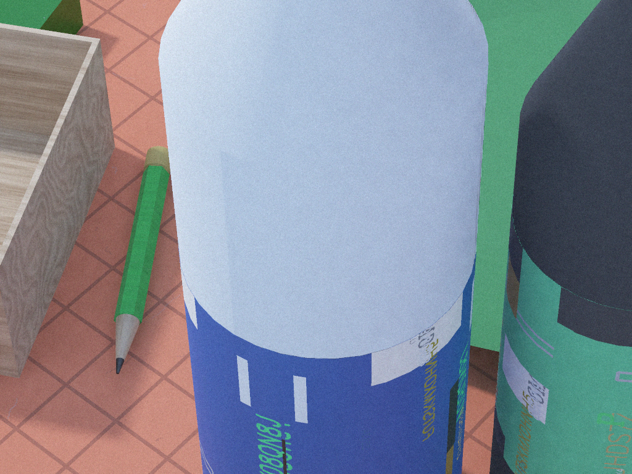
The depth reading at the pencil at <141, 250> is 785 millimetres.
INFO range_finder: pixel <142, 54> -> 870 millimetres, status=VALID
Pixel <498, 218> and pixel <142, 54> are 178 millimetres apart.
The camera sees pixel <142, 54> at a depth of 870 millimetres.
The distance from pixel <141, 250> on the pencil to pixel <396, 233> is 267 millimetres.
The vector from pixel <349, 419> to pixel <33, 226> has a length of 199 millimetres.
